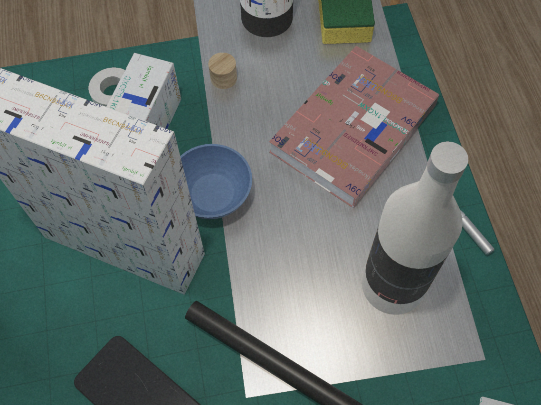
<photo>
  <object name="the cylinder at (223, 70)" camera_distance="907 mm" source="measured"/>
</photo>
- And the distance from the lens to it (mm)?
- 907 mm
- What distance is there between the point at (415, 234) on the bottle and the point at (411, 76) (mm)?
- around 391 mm
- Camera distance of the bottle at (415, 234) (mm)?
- around 612 mm
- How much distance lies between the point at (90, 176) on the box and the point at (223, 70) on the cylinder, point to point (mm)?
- around 364 mm
